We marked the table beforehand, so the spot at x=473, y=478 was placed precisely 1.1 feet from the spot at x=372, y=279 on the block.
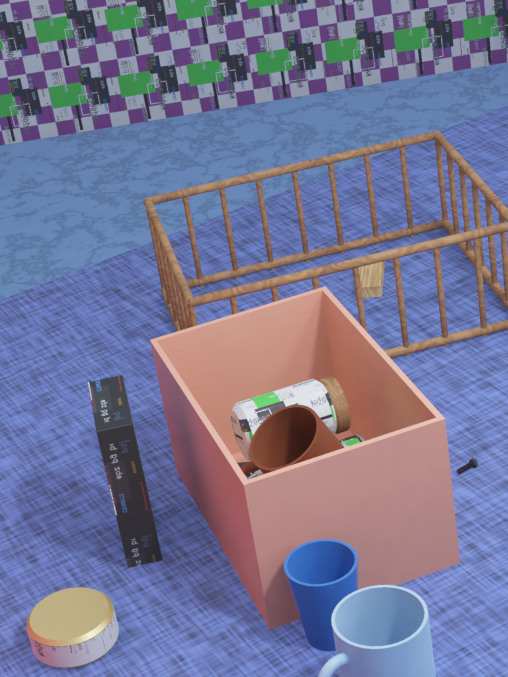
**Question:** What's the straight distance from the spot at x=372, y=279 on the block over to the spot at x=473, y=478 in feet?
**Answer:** 1.1 feet

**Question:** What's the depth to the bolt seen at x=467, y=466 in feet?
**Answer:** Depth: 4.4 feet.

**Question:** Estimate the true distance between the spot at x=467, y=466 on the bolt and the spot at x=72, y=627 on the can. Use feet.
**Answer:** It comes to 1.2 feet.

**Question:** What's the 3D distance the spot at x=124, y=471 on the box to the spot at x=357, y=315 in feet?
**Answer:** It comes to 1.3 feet.

